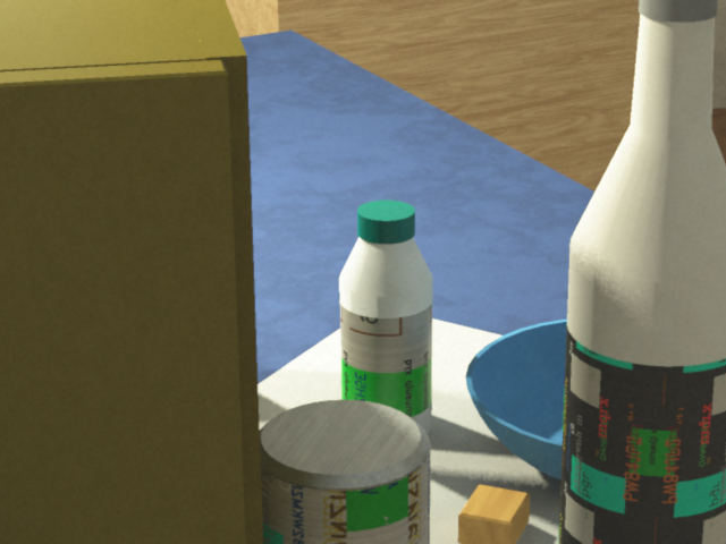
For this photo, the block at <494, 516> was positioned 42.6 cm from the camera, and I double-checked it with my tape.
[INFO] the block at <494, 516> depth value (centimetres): 42.6
